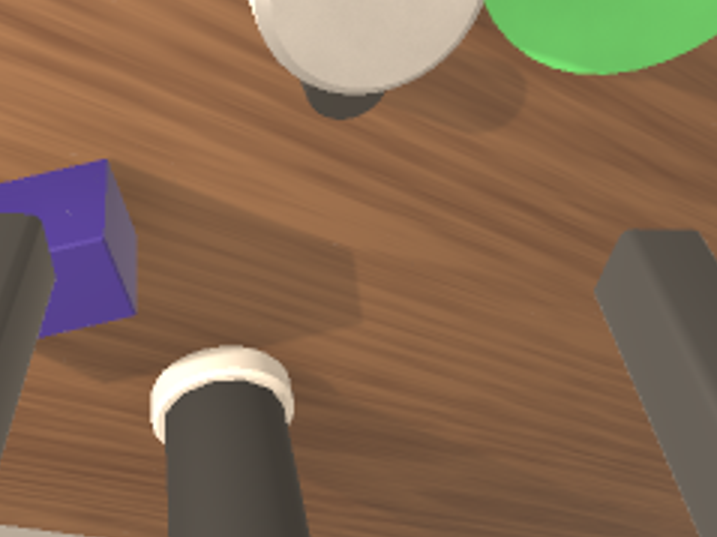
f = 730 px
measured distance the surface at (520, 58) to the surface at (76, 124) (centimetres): 21.6
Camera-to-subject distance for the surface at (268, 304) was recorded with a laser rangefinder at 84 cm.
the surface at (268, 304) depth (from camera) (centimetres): 84
